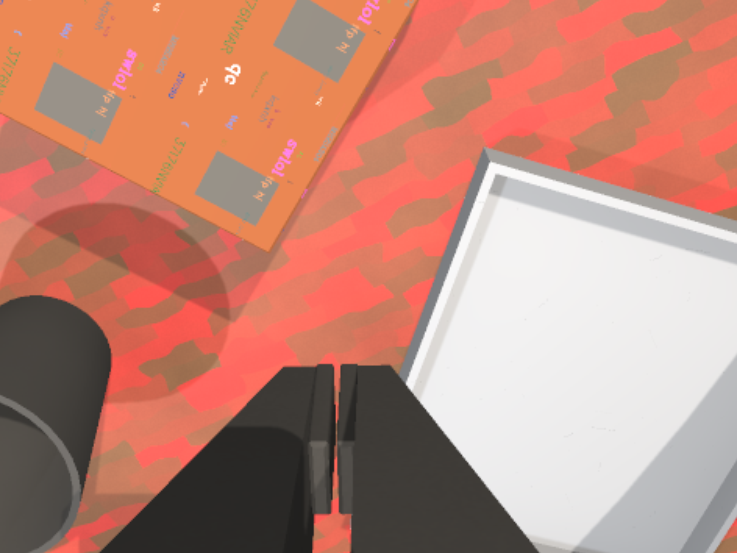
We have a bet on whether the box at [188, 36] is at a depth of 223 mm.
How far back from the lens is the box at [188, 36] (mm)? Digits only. 237
